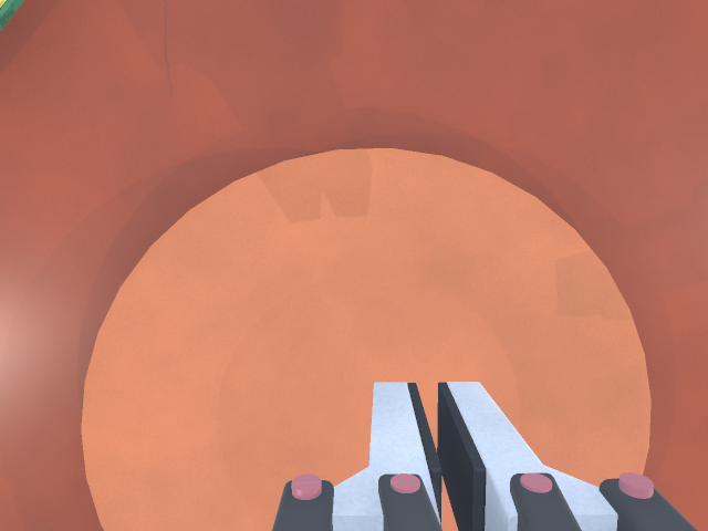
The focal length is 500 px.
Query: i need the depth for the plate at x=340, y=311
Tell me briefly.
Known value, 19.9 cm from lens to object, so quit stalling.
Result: Depth: 19.9 cm.
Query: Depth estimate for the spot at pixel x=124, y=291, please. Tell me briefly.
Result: 18 cm.
